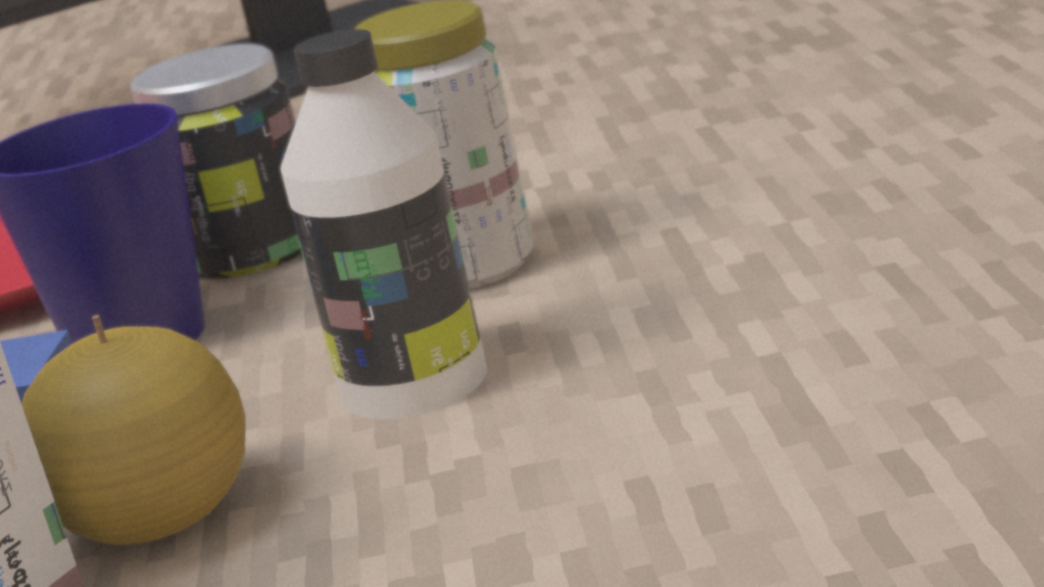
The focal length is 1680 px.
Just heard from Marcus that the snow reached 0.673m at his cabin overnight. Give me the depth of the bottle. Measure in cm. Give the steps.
Physical span ≈ 15.4 cm
Edge pixels: (328, 33), (423, 413)
Apparent span = √((423 - 328)² + (413 - 33)²) = 392 px
Distance from the camera = focal length × physical span / apparent span = 1680 × 15.4 / 392 = 66.0 cm
